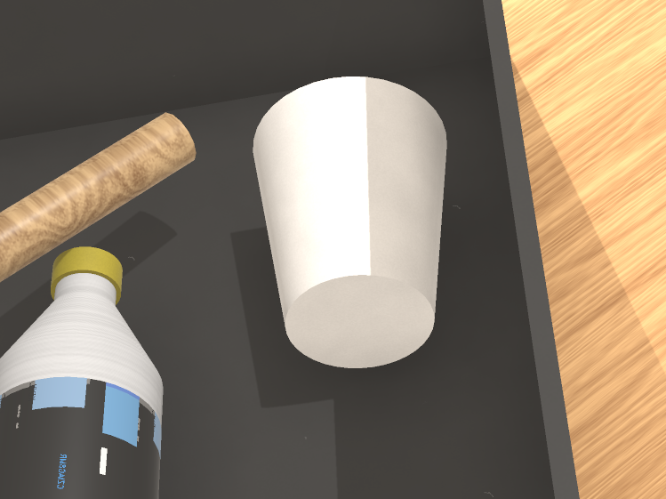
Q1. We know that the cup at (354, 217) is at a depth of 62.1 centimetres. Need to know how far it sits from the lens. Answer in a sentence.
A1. Relative to the camera, the cup at (354, 217) sits at a depth of 62.1 centimetres.

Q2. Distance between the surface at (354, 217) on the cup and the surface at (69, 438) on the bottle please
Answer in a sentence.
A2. The Euclidean distance from the surface at (354, 217) on the cup to the surface at (69, 438) on the bottle measures 13.9 centimetres.

